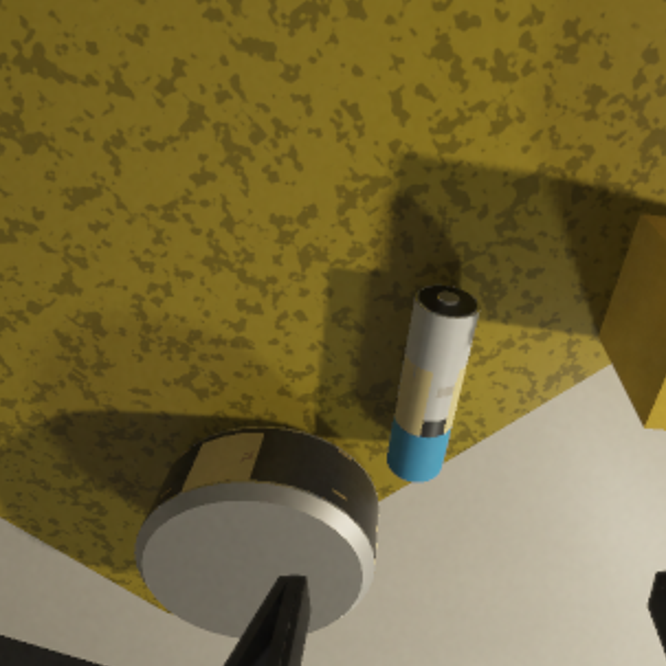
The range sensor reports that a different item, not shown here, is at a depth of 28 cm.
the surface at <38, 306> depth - 21.2 cm
